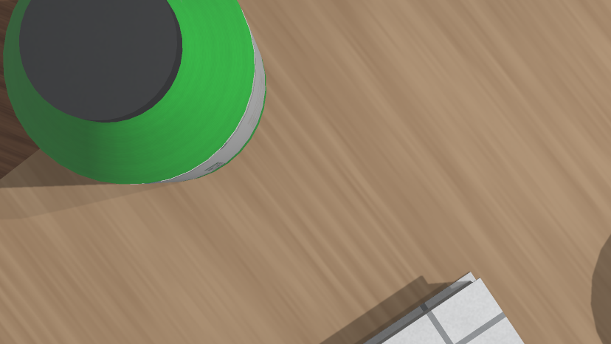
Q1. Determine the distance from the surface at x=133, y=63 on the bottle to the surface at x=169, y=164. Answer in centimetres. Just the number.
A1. 4.8

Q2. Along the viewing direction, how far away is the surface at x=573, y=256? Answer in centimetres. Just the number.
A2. 46.8

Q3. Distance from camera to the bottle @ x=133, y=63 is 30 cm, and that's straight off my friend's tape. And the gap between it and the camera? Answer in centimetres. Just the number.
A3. 30

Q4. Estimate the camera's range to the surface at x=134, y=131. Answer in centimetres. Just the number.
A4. 32.5

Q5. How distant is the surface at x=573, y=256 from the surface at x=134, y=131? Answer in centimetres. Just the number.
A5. 17.5

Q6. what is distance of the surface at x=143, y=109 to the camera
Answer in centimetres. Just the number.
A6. 30.7

